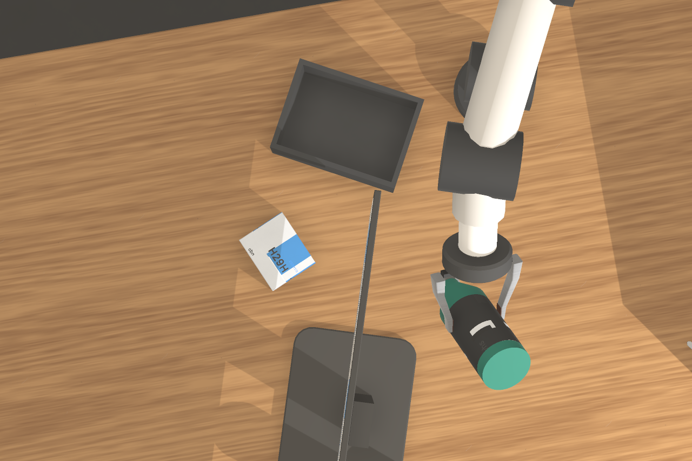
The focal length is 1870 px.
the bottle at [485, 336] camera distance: 2.19 meters.
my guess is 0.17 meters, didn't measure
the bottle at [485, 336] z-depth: 2.19 meters.
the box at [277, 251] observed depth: 2.56 meters.
